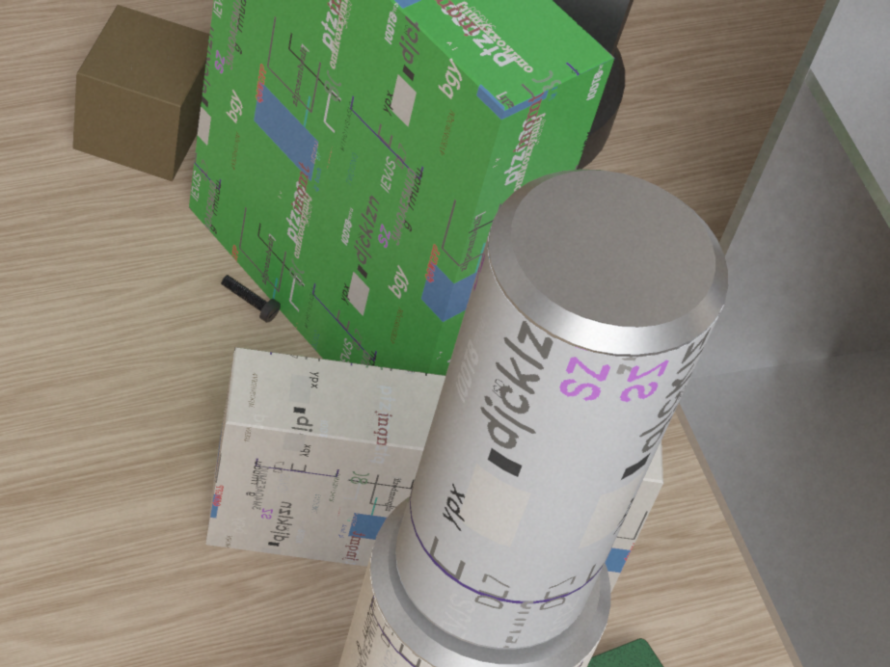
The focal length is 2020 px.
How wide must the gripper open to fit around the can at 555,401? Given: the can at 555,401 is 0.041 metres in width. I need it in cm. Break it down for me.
Physical size = 4.1 cm (your figure)
So the width is 4.1 cm.
